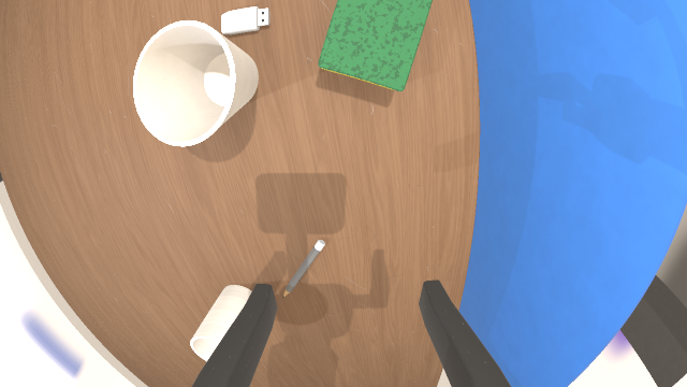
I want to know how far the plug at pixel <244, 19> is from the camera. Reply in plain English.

The camera is 15.8 cm from the plug at pixel <244, 19>.

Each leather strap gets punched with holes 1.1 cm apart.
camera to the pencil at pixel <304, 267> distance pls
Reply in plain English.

Estimated at 25.8 cm.

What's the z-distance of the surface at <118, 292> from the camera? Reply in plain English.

I'd estimate 30.2 cm.

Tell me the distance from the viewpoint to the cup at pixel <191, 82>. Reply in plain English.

The depth is 16.7 cm.

